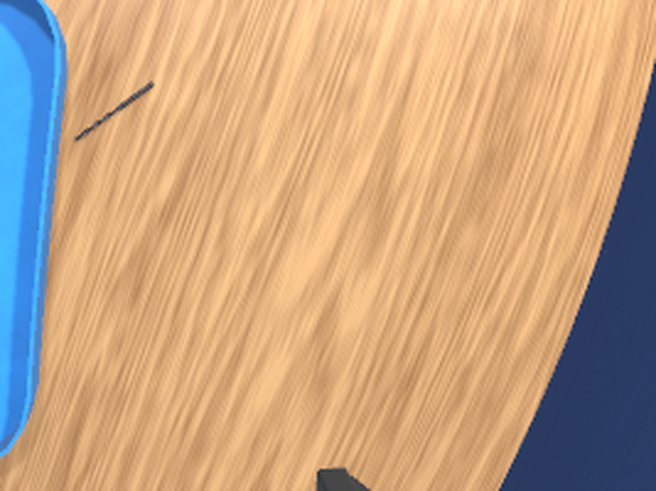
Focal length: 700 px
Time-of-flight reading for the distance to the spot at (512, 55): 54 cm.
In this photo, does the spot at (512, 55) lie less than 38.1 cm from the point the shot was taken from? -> Nope.
